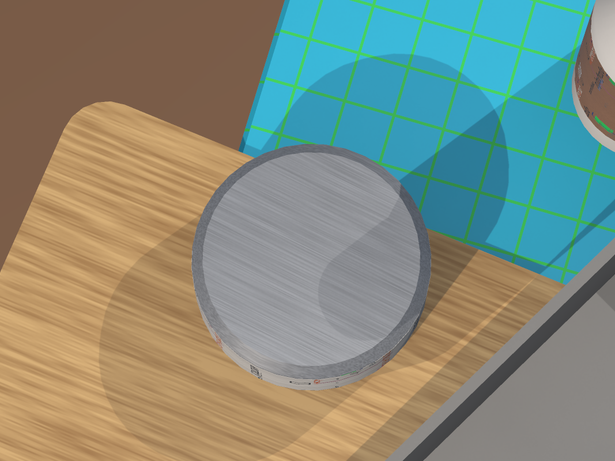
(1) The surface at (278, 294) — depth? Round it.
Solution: 111 cm.
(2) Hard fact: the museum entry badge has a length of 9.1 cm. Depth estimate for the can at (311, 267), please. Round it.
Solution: 111 cm.
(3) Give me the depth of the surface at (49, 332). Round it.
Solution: 114 cm.
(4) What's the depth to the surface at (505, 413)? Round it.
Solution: 113 cm.
